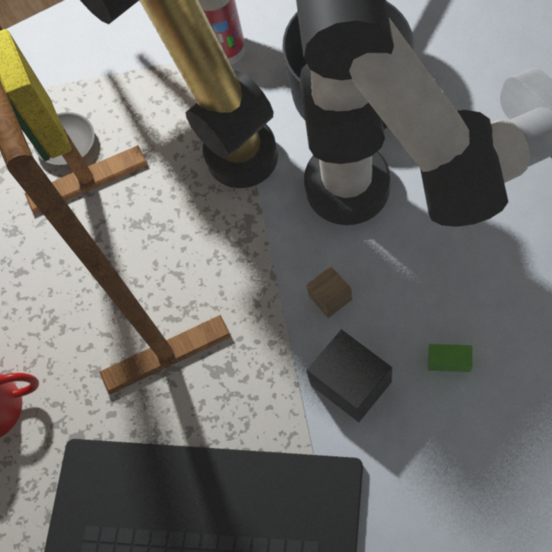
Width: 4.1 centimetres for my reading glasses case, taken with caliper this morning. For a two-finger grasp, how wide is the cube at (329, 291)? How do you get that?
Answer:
Depth ≈ 102.8 cm
Endpoints: (315, 304), (343, 280)
Size in pixels = √((343 − 315)² + (304 − 280)²) = 37 px
Focal length ≈ 850 px
True size = depth × size in pixels ÷ focal length = 102.8 × 37 ÷ 850 = 4.5 cm
